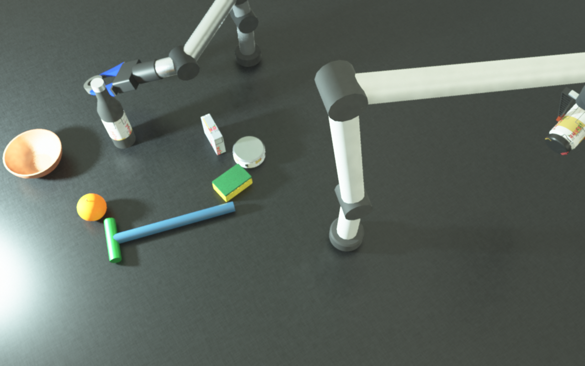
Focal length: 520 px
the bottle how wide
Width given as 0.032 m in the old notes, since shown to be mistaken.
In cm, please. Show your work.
Depth ~ 129.1 cm
Opposite edges: (100, 118), (122, 107)
Span in the image = sqrt((122 - 100)**2 + (118 - 107)**2) = 25 px
True span = depth * span in the image / focal length = 129.1 * 25 / 520 = 6.2 cm
